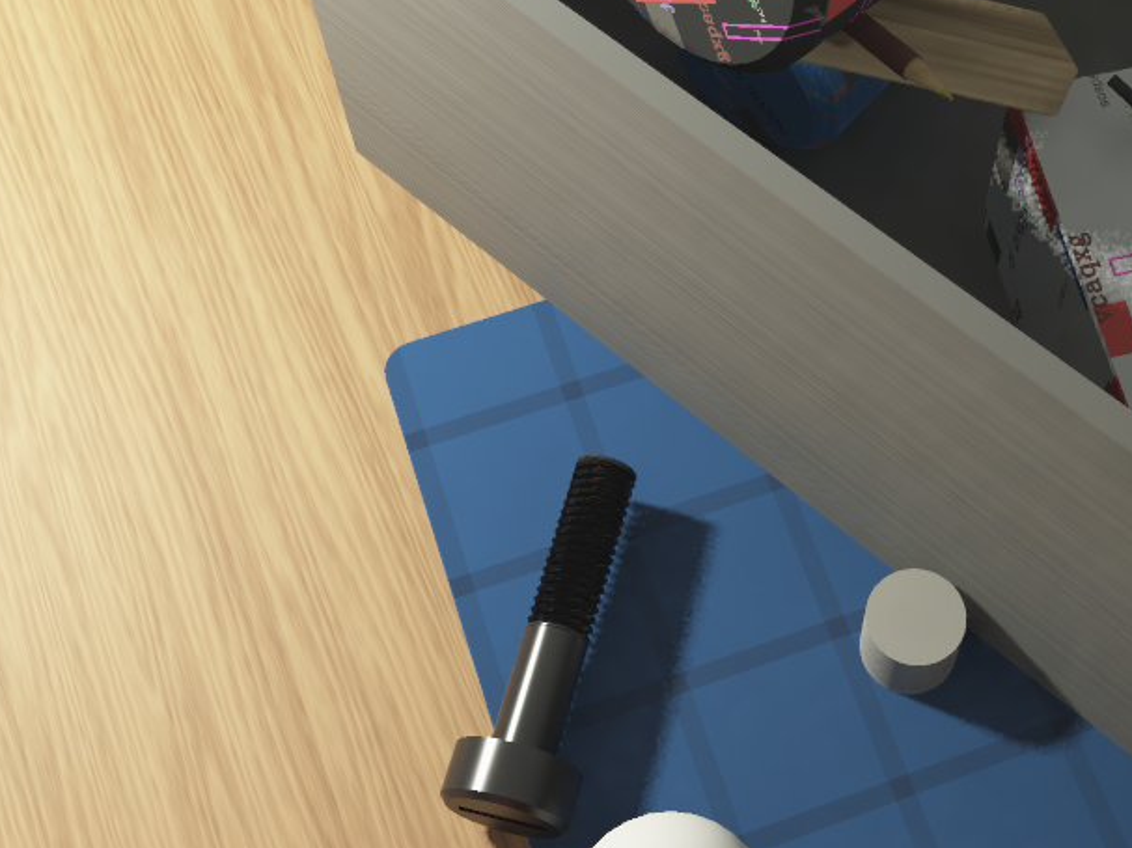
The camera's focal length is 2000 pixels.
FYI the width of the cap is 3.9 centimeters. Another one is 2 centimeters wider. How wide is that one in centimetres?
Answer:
5.9 centimeters
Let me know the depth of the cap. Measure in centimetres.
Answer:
79.5 centimeters
